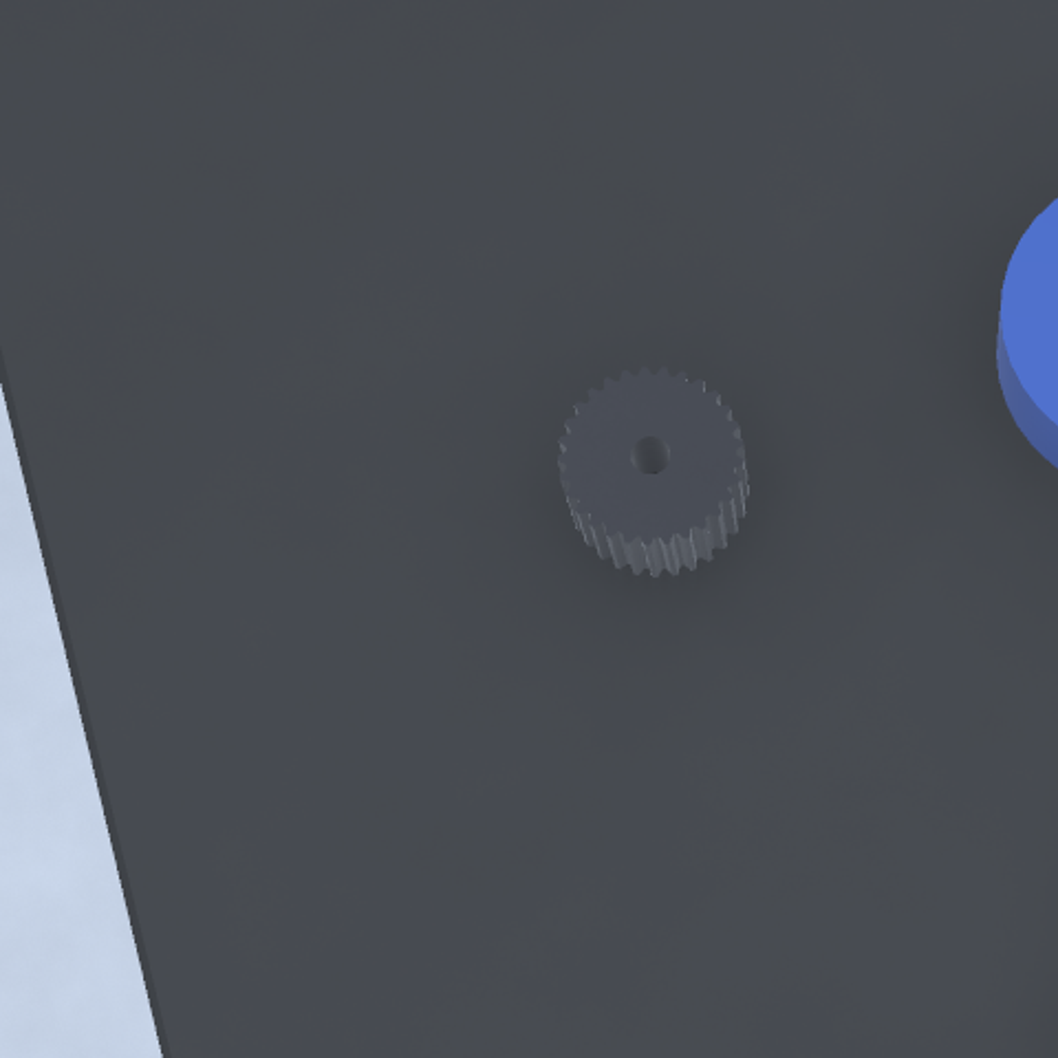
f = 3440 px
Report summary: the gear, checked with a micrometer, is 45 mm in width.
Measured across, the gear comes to 45 mm.
